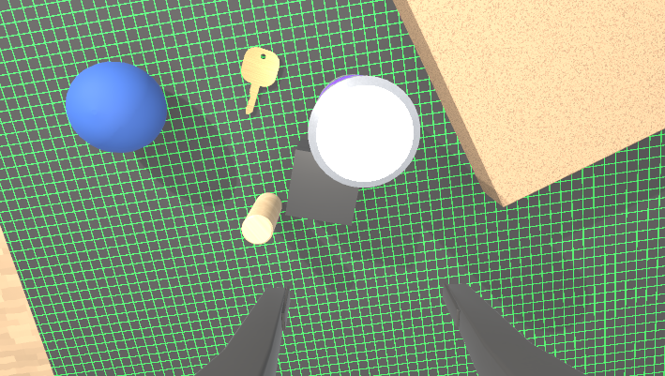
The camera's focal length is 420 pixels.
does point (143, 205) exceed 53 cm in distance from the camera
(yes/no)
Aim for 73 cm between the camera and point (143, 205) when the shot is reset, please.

No

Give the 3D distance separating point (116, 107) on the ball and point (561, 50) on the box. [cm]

28.7

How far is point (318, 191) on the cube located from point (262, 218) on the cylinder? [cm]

4.3

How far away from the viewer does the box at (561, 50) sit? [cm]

27.1

